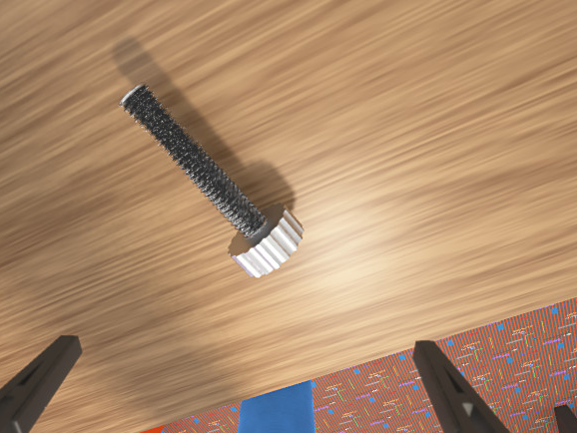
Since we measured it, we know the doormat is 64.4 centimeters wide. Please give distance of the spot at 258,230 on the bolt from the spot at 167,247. About 8.4 centimeters.
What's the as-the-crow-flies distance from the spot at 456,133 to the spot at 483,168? About 3.2 centimeters.
